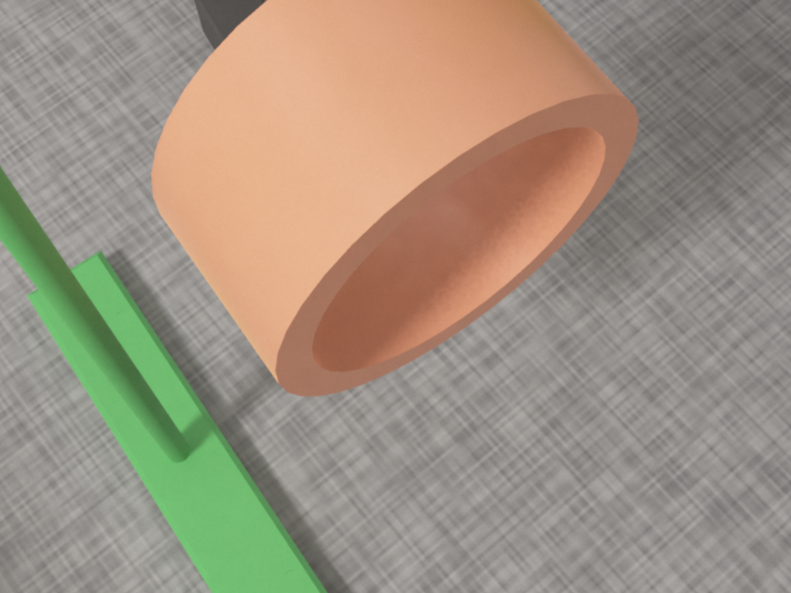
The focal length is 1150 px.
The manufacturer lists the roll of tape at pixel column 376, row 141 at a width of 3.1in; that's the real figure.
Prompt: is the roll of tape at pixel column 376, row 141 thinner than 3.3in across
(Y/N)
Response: Y

